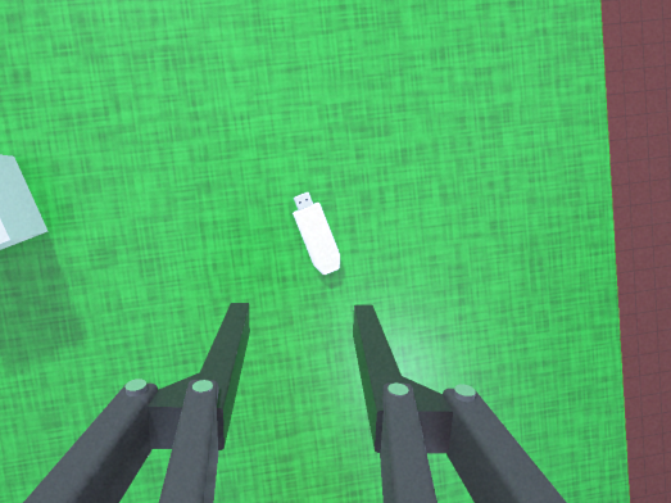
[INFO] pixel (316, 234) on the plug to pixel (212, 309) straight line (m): 0.065
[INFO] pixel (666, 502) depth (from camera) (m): 1.445
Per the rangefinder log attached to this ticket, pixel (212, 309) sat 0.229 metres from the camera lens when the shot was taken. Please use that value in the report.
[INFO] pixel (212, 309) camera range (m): 0.229
